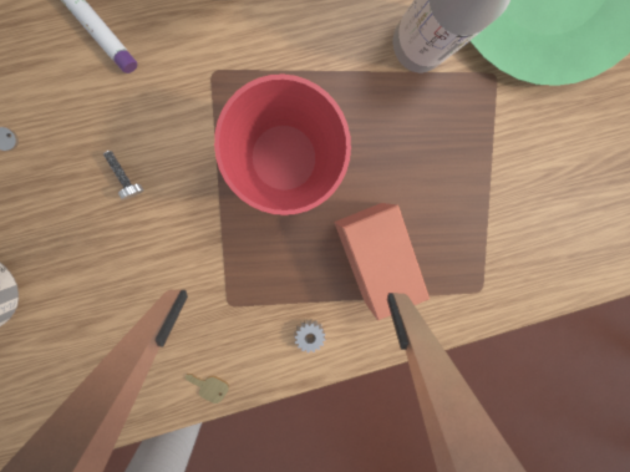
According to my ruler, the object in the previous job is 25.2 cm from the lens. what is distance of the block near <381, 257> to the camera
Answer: 25.9 cm
